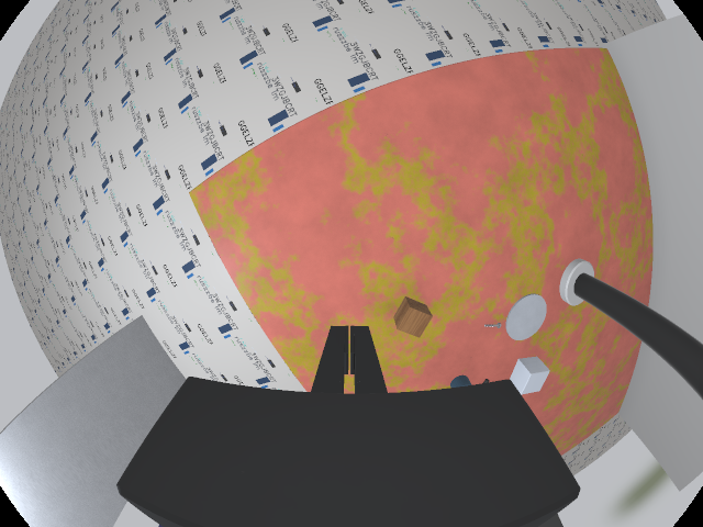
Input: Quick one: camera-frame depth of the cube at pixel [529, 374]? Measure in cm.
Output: 36.8 cm from the camera.
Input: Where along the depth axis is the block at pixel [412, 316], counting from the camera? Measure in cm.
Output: 34.8 cm or so.
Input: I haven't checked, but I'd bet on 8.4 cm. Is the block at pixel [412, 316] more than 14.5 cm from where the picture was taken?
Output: Yes
